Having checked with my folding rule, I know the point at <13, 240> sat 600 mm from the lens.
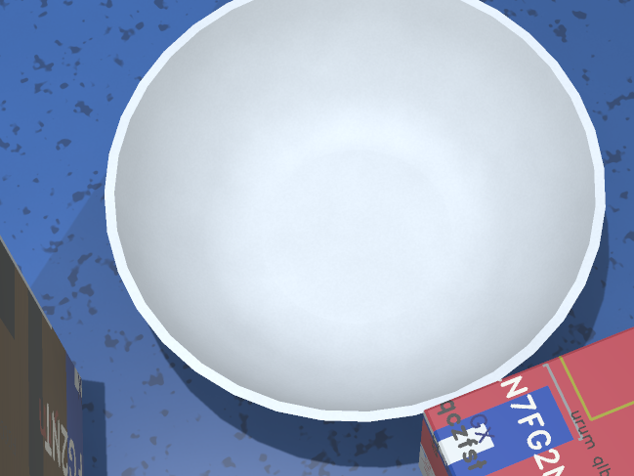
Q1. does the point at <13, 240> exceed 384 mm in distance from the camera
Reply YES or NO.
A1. YES.

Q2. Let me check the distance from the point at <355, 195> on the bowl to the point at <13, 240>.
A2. 139 mm.

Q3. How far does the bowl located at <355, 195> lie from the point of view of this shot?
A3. 597 mm.

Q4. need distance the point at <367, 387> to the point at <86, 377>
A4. 112 mm.

